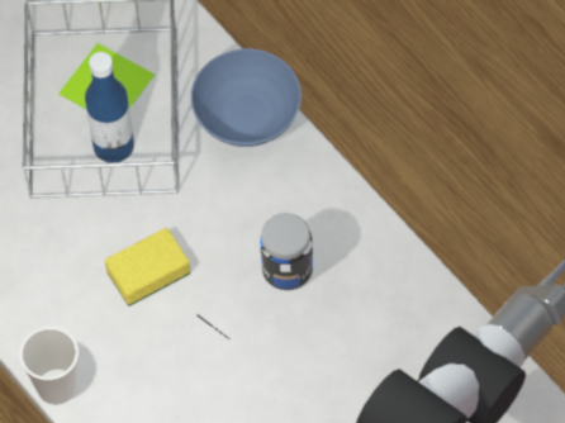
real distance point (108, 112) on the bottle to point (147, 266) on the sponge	22 cm
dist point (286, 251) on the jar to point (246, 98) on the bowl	33 cm
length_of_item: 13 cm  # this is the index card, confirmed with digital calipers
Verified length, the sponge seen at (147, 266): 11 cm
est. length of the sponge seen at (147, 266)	11 cm
